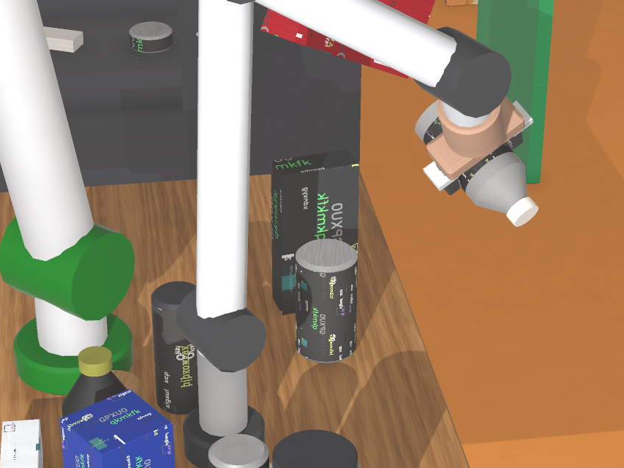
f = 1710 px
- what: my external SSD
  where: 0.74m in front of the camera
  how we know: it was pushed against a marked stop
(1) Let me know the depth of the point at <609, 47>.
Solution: 4.46m
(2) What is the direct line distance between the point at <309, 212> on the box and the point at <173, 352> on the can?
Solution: 0.25m
